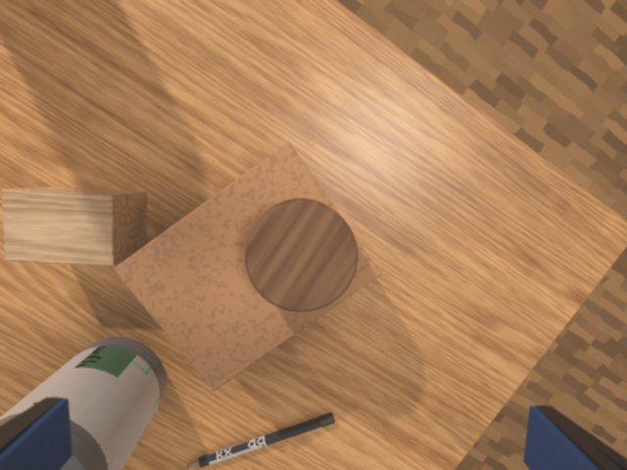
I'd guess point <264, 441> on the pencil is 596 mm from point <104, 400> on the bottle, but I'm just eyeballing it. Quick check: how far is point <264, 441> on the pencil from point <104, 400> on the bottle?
About 116 mm.
